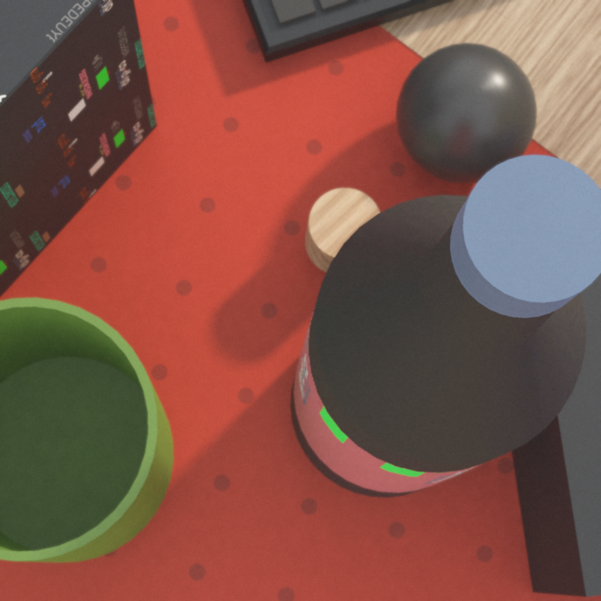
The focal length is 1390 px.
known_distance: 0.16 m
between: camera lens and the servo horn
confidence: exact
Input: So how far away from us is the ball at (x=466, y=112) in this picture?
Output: I'd say 0.537 m.
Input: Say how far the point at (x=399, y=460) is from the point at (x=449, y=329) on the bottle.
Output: Roughly 0.086 m.
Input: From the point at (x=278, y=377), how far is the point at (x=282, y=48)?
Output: Looks like 0.138 m.
